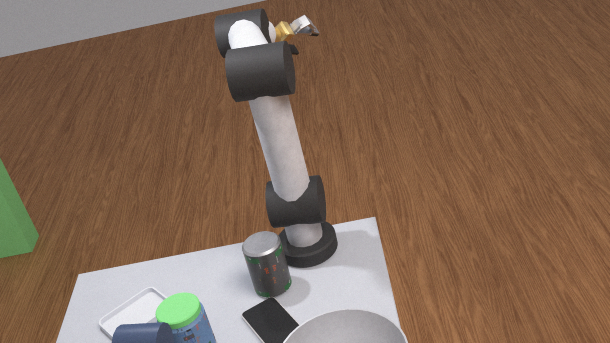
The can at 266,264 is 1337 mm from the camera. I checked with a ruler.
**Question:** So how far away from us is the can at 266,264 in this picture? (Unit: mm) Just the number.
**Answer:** 1337

